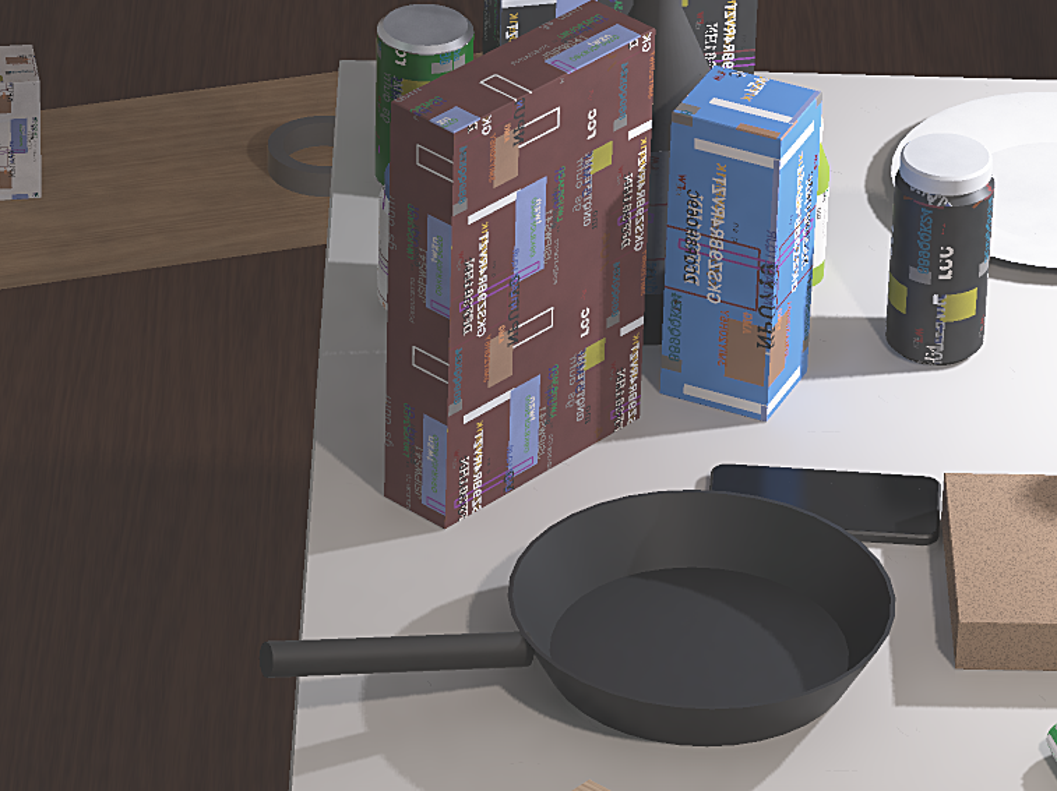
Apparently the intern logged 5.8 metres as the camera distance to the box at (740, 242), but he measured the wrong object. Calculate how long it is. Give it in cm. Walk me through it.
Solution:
Distance ≈ 445.4 cm
Edges: (730, 410), (748, 74)
Apparent size = sqrt((748 - 730)^2 + (410 - 74)^2) = 336 px
Focal length ≈ 6840 px
Real size = distance * apparent size / focal length = 445.4 * 336 / 6840 = 21.9 cm
